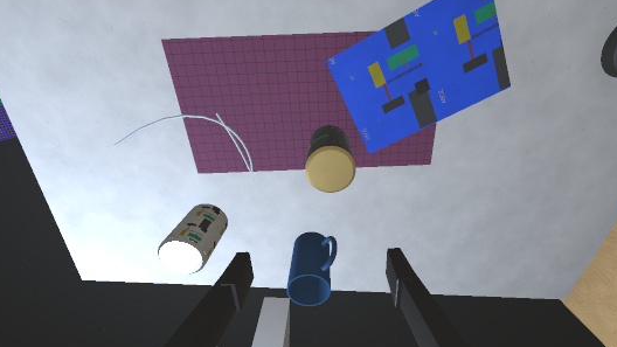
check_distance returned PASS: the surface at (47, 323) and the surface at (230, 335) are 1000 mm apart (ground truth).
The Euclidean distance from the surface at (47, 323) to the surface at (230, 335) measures 1000 mm.
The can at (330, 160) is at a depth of 290 mm.
